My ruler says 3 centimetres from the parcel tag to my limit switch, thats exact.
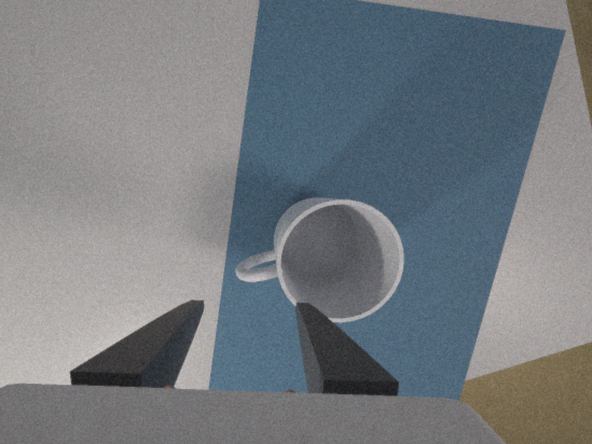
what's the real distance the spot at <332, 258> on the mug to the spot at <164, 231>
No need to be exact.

18 centimetres

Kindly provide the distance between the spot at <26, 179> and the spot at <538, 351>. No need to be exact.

59 centimetres

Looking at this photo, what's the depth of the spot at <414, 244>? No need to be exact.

31 centimetres

